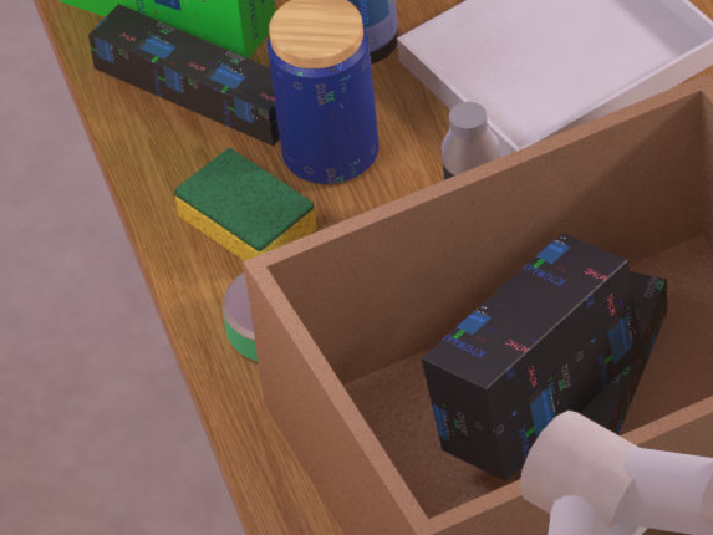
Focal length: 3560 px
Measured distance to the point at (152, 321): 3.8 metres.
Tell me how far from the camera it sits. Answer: 3.8 metres
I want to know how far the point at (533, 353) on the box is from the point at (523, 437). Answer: about 0.07 metres
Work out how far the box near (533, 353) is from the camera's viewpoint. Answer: about 2.66 metres
